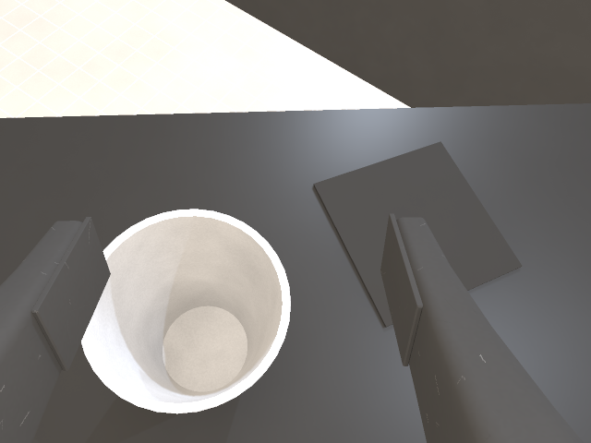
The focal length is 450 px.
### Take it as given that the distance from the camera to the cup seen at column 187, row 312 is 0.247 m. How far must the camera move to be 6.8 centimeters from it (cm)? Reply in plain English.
Going by the figure you gave, it's 17.9 centimeters.

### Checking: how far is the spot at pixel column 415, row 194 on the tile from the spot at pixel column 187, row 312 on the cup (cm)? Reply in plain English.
It comes to 16.1 centimeters.

